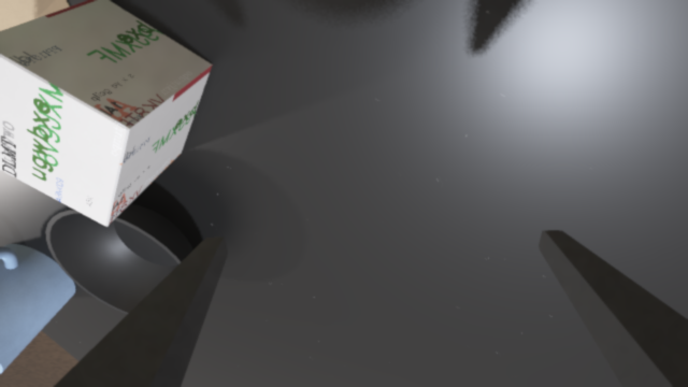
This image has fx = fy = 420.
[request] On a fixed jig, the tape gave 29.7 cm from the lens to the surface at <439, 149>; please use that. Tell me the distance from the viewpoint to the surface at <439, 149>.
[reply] 29.7 cm
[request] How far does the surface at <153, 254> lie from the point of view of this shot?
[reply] approximately 44.6 cm
